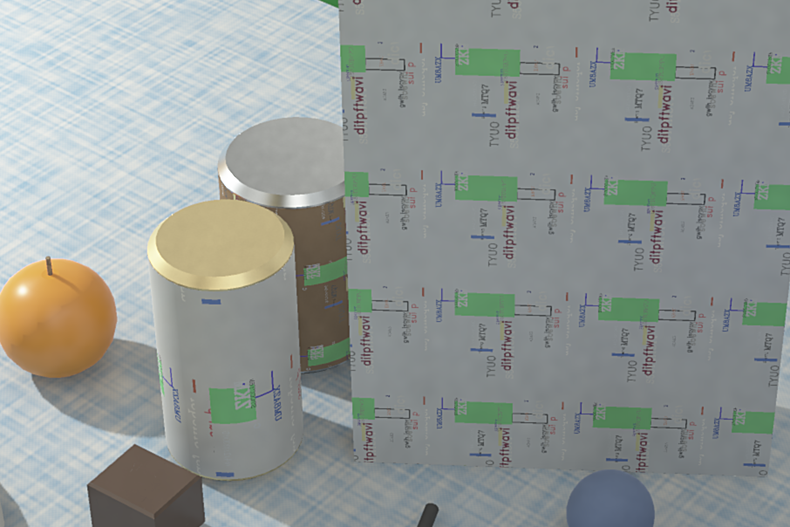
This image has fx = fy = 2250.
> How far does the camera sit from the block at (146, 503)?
The block at (146, 503) sits about 100.6 centimeters away.
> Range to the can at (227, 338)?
Roughly 100.5 centimeters.
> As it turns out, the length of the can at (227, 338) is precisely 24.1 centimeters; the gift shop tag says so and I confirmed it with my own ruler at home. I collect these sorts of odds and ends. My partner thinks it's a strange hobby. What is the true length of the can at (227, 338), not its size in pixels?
That's given as 24.1 centimeters.
